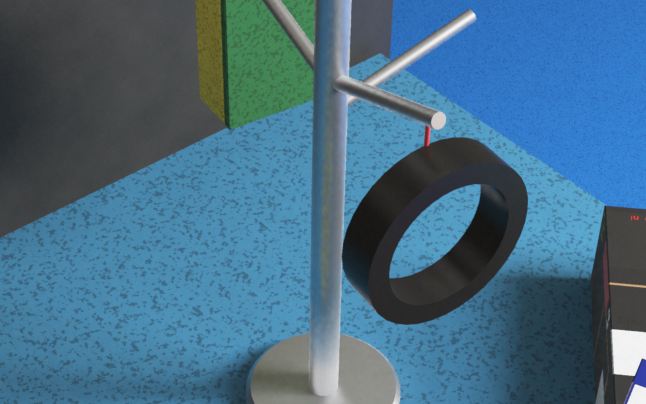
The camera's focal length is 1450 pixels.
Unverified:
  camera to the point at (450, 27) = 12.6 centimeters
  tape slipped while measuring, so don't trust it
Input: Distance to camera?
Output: Around 82 centimeters.
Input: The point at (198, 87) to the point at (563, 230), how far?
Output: Around 30.2 centimeters.
